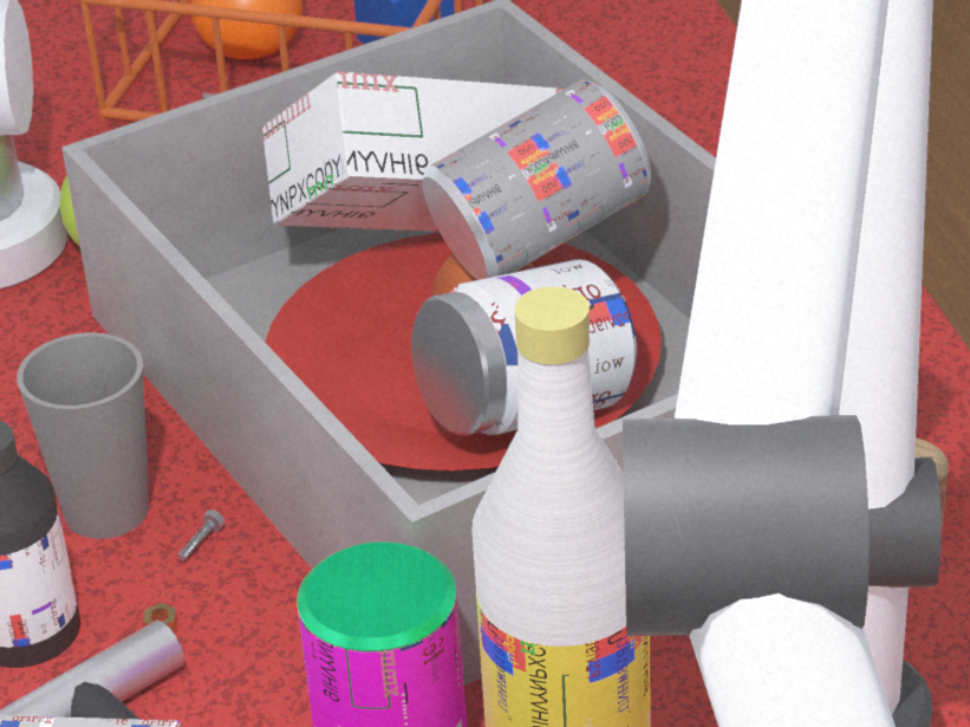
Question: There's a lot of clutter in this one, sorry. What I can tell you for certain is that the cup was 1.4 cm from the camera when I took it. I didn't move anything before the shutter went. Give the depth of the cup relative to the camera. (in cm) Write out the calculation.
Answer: 1.4 cm can't be right, so I'll go by the picture.
True size ≈ 11.0 cm
Edges: (78, 333), (87, 537)
Size in the image = sqrt((87 - 78)^2 + (537 - 333)^2) = 204 px
Focal length ≈ 2510 px
Distance from the camera = focal length * true size / size in the image = 2510 * 11.0 / 204 = 135.3 cm
